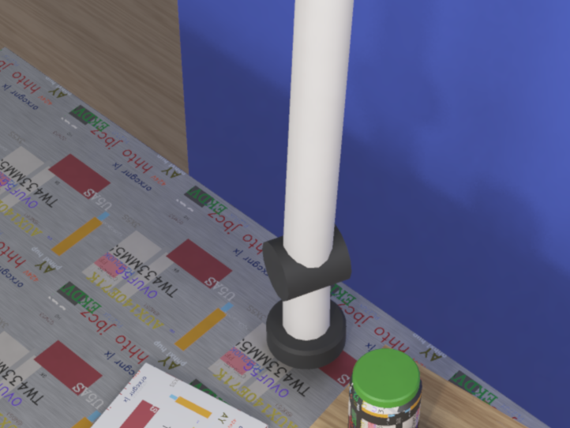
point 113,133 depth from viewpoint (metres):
2.4
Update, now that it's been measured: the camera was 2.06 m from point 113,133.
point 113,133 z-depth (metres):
2.06
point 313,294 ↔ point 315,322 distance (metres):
0.04
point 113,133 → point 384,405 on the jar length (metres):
0.56
